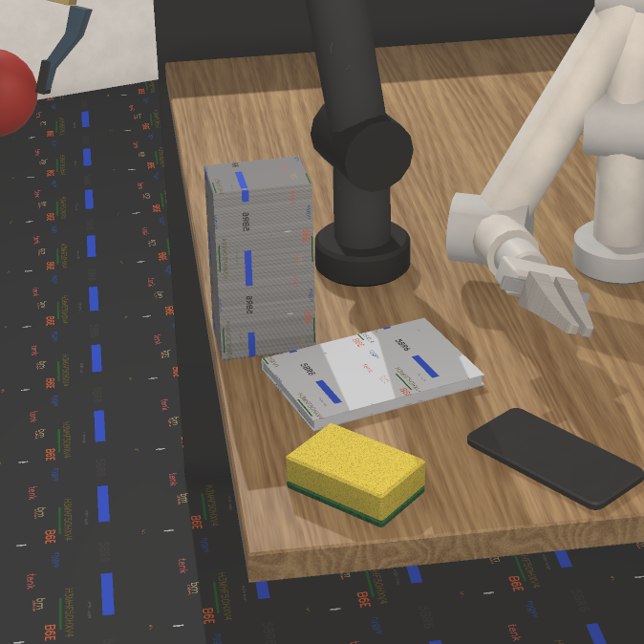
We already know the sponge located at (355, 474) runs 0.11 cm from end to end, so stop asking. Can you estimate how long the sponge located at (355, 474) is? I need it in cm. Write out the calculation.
0.11 cm can't be right, so I'll go by the picture.
Distance from the camera ≈ 144.3 cm
Edge pixels: (294, 450), (415, 499)
Span in pixels = √((415 − 294)² + (499 − 450)²) = 131 px
Focal length ≈ 1710 px
Actual span = distance from the camera × span in pixels ÷ focal length = 144.3 × 131 ÷ 1710 = 11.1 cm
